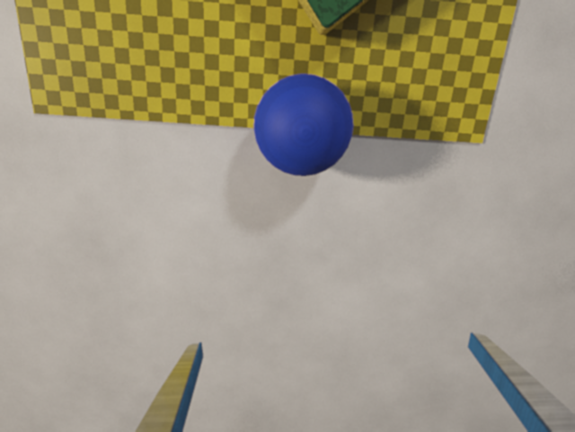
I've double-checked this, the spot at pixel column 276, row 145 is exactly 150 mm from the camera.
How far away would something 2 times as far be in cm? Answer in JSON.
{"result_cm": 30}

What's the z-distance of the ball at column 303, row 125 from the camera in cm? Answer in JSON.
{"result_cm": 14.3}

